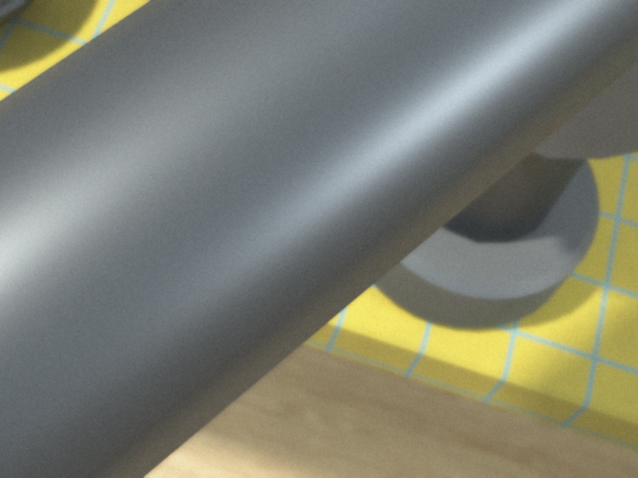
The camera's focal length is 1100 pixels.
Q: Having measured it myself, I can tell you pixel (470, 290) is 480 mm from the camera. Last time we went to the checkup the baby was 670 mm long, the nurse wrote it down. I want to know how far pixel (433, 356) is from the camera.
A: 510 mm
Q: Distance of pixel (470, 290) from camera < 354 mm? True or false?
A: false
